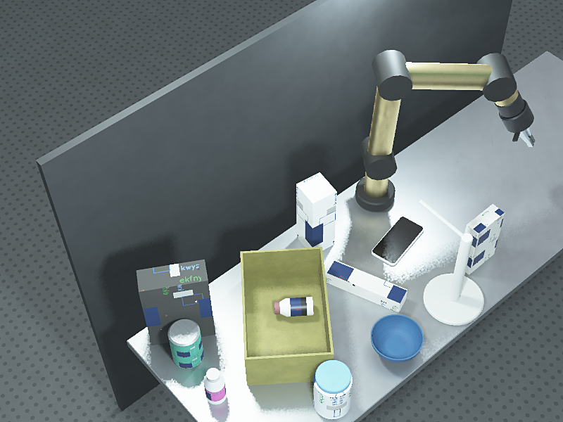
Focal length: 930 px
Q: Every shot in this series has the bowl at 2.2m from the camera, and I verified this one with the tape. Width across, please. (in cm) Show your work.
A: Depth = 220.0 cm (from the question)
Opposite edges: (371, 338), (423, 338)
Size in pixels = 423 − 371 = 52 px
True size = depth × size in pixels ÷ focal length = 220.0 × 52 ÷ 930 = 12.3 cm
